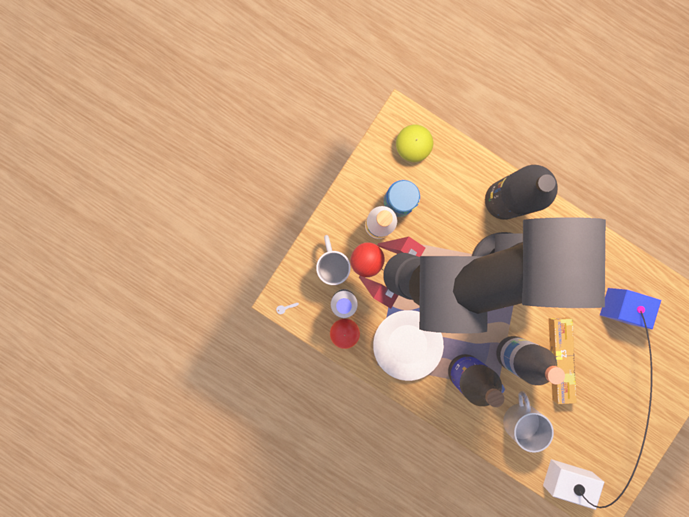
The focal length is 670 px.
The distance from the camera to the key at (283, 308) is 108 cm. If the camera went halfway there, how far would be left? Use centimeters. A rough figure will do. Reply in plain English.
It works out to 54 cm.
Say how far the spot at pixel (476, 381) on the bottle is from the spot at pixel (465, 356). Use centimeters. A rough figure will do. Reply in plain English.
It comes to 14 cm.
